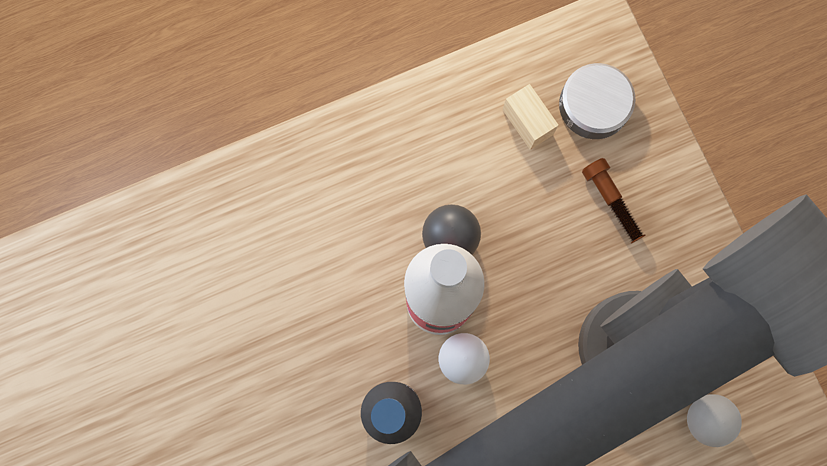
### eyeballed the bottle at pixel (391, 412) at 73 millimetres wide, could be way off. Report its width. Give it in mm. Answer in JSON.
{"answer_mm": 58}

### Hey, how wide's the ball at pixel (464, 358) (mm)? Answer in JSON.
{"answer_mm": 55}

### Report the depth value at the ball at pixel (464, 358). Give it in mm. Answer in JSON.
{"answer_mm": 938}

